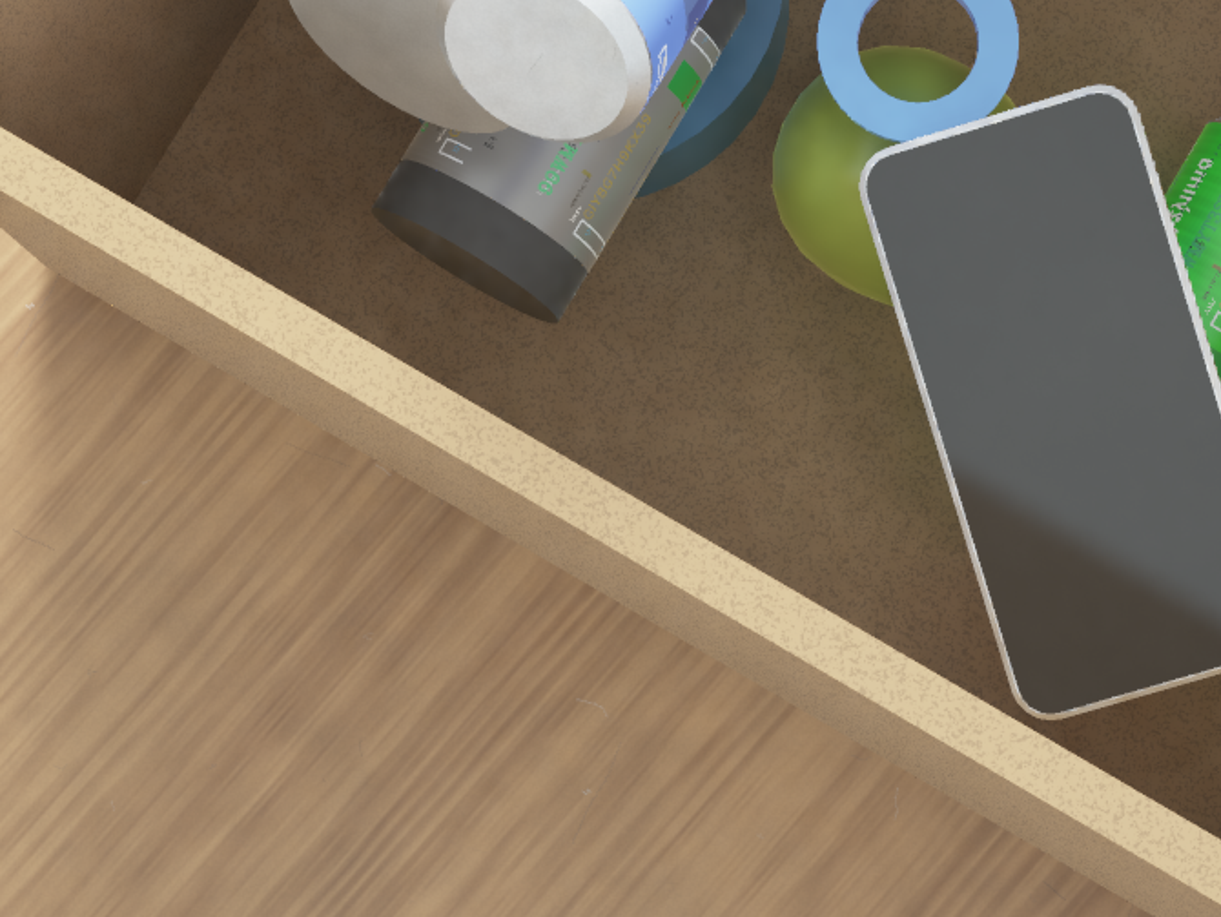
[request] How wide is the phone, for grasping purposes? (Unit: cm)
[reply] Around 7.5 centimeters, I'd say.
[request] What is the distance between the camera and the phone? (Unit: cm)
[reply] 114.4 centimeters or so.
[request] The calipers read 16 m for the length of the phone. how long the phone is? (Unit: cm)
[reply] I think there's been a mix-up: it looks like 15.6 centimeters, not 16 m.
